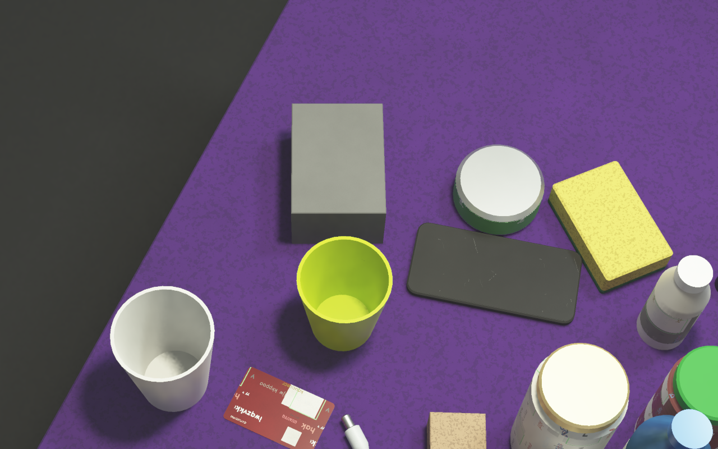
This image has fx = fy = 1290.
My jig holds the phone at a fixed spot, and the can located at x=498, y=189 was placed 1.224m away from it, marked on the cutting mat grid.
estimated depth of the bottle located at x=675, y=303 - 1.114m
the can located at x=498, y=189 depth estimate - 1.224m
